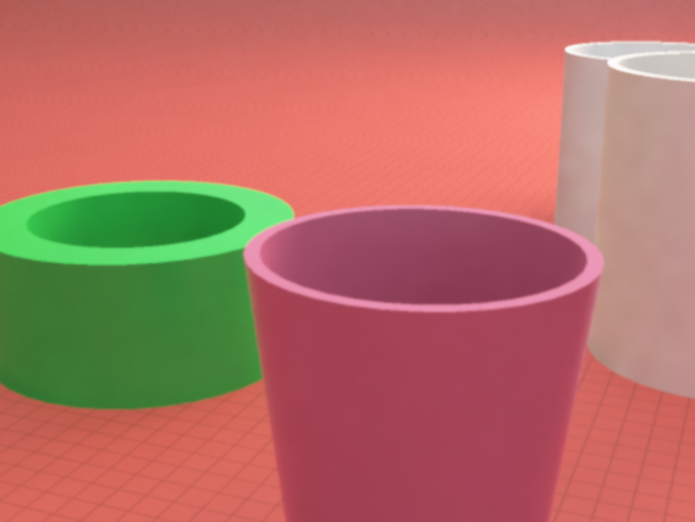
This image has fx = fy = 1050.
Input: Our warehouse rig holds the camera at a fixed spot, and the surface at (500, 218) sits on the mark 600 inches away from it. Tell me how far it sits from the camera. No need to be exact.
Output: I think there's been a mix-up: it looks like 9 inches, not 600 inches.
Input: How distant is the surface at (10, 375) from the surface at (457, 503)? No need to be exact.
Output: Roughly 8 inches in a straight line.
